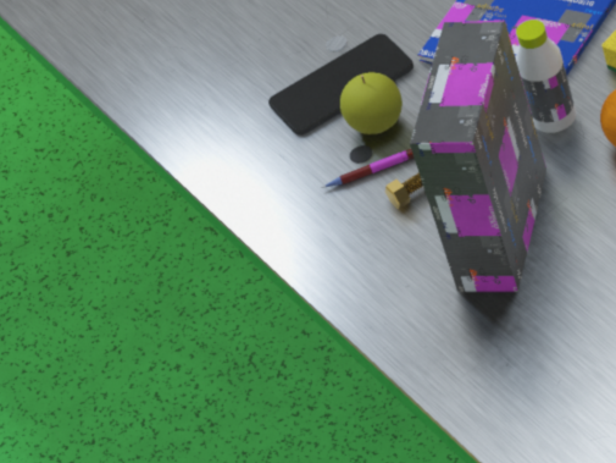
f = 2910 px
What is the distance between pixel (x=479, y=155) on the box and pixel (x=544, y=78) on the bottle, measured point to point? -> approximately 0.24 m
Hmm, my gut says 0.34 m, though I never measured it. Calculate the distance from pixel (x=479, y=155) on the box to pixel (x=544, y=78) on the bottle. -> approximately 0.24 m
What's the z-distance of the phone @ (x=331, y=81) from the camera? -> approximately 3.17 m
